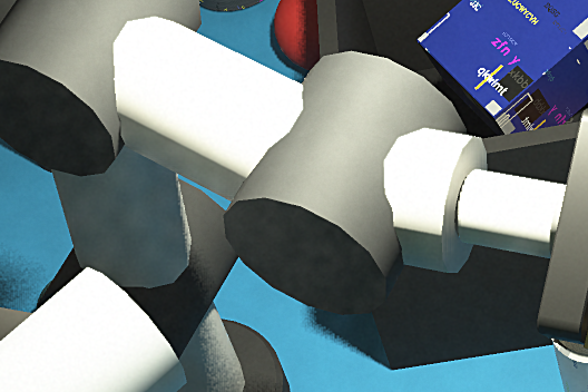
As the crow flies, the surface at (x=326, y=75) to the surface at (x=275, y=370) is 0.41 metres.
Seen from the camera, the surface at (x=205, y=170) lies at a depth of 1.26 metres.
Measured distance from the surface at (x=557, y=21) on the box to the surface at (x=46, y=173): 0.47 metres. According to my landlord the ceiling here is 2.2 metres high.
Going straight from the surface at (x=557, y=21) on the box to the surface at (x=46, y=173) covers 0.47 metres.
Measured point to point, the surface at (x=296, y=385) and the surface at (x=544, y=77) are 0.29 metres apart.
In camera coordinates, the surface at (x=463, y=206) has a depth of 1.2 metres.
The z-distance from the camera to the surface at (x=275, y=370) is 1.6 metres.
